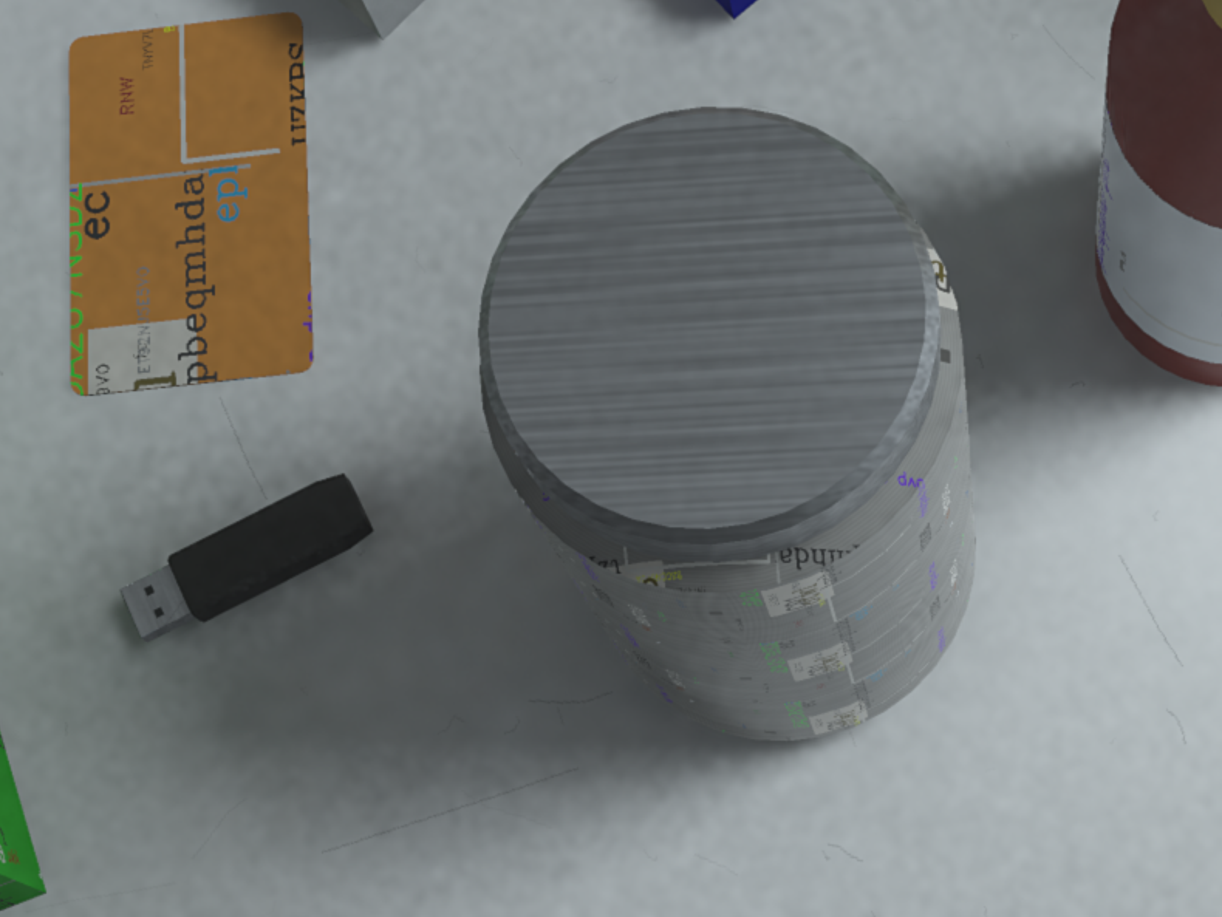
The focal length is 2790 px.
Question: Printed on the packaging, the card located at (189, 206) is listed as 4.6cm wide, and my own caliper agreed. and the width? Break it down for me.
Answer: Actual size = 4.6 cm (given)
So the width is 4.6 cm.
